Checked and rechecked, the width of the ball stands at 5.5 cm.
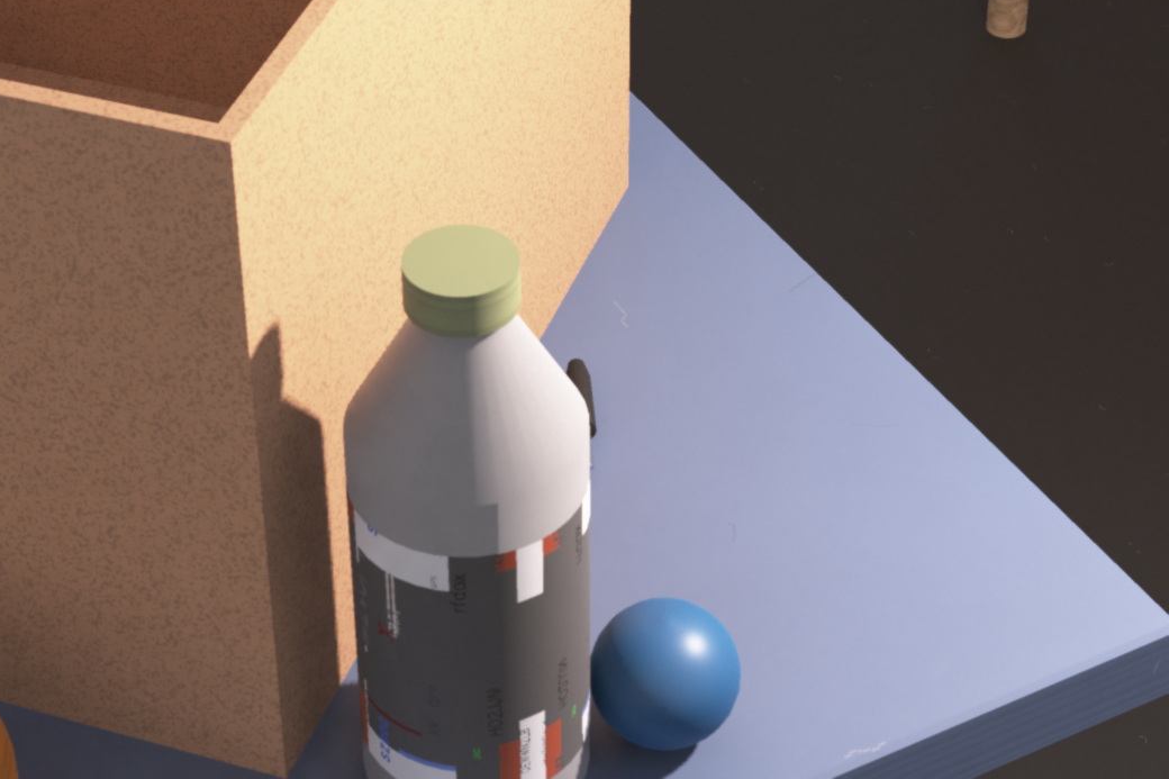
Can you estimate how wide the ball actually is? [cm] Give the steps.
Real span: about 5.5 cm (given)
Answer: 5.5 cm
